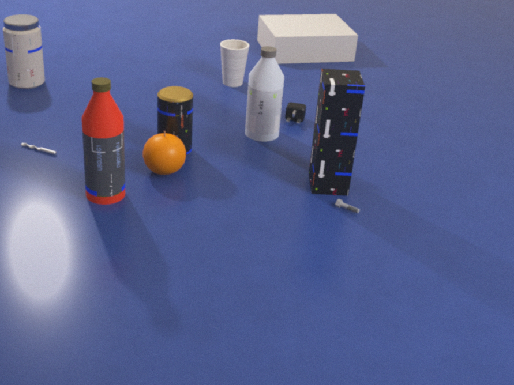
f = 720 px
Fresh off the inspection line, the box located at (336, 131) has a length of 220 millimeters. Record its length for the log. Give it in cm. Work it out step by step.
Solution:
Real span ~ 22.0 cm (as stated)
Answer: 22.0 cm
